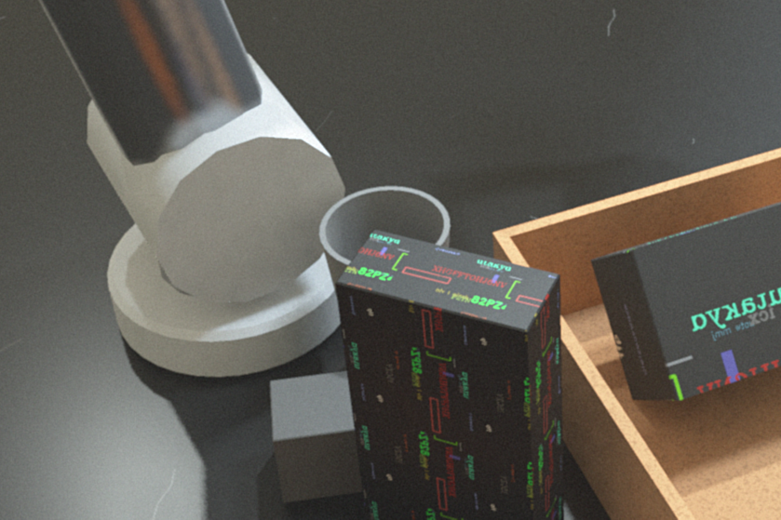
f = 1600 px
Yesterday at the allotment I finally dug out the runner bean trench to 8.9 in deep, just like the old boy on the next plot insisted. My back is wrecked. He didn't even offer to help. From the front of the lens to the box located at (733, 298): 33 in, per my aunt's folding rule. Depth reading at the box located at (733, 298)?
The depth is 33 in.

